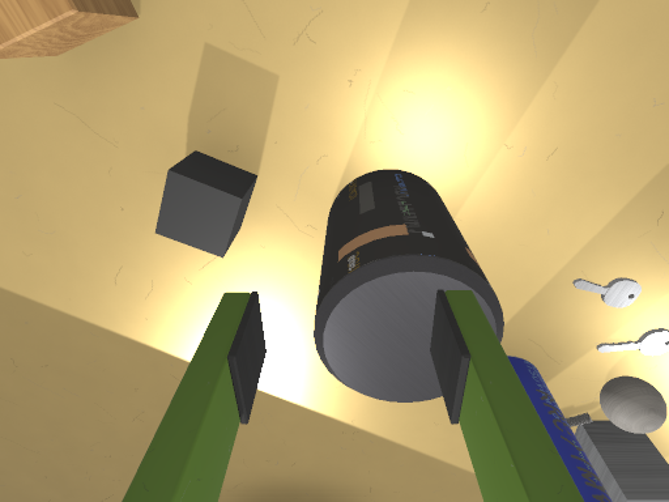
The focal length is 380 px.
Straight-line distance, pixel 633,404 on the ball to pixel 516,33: 26 cm.
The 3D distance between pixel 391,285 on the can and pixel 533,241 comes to 15.6 cm.
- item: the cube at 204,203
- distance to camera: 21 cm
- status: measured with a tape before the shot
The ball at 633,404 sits 28.4 cm from the camera.
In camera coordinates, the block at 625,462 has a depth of 30.7 cm.
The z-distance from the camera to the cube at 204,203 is 21 cm.
